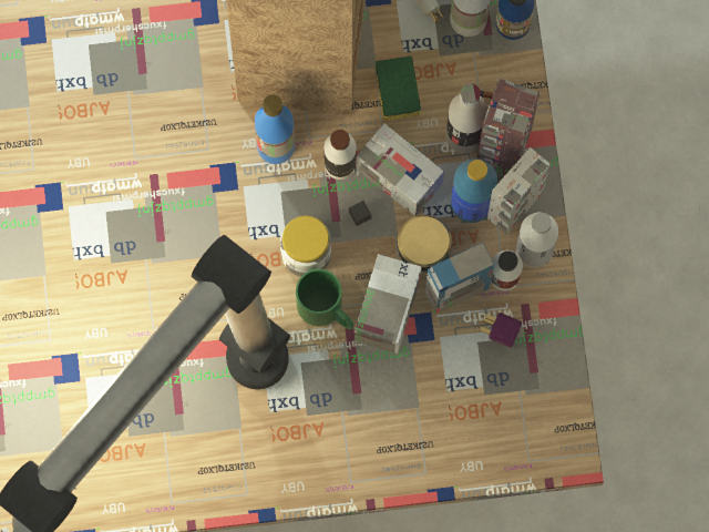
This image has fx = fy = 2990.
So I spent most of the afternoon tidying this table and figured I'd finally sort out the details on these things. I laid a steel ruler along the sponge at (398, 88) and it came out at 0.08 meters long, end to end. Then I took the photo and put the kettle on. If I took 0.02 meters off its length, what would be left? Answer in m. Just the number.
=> 0.06
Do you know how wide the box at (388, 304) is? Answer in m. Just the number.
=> 0.06
